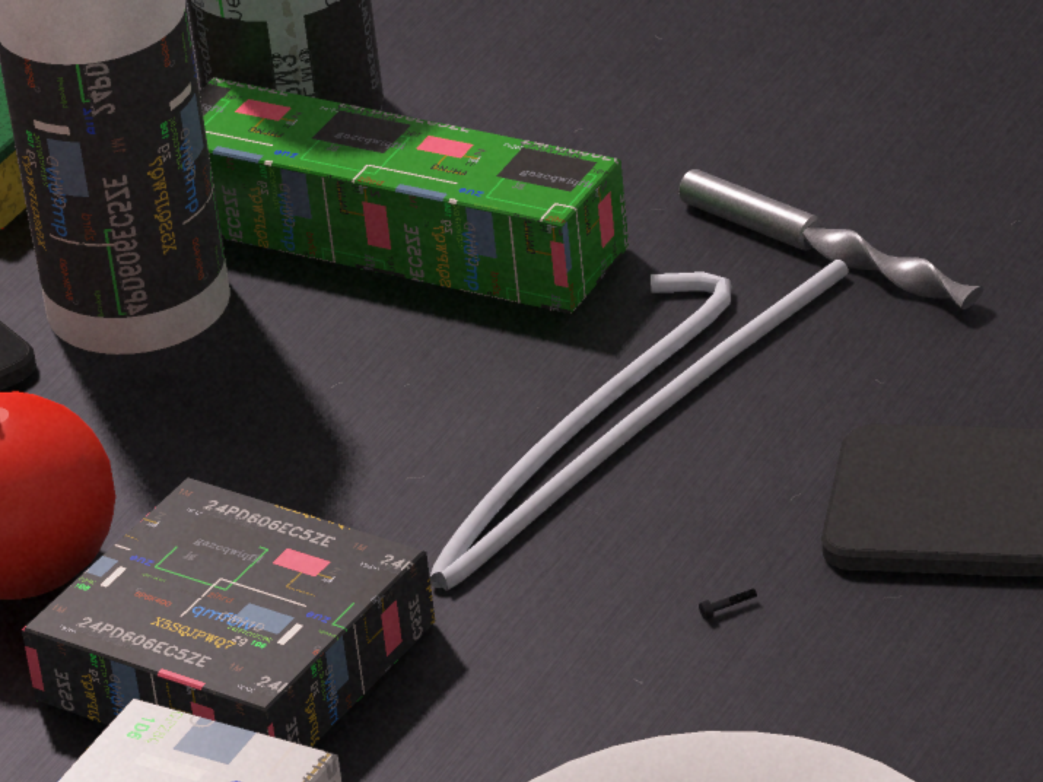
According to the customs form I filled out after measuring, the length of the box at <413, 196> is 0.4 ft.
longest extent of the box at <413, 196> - 0.4 ft.
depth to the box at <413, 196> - 4.3 ft.
